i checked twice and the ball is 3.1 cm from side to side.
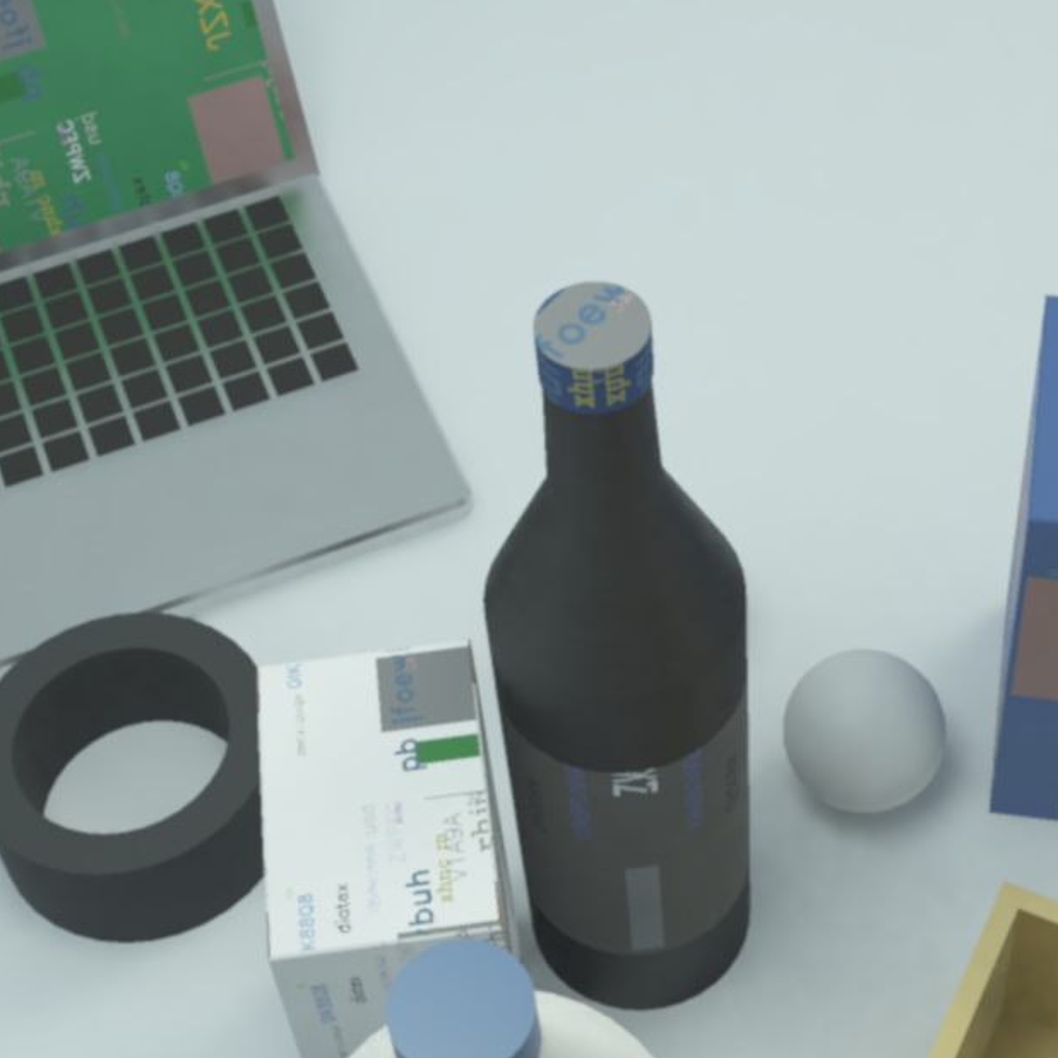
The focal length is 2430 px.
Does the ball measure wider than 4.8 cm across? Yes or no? No.
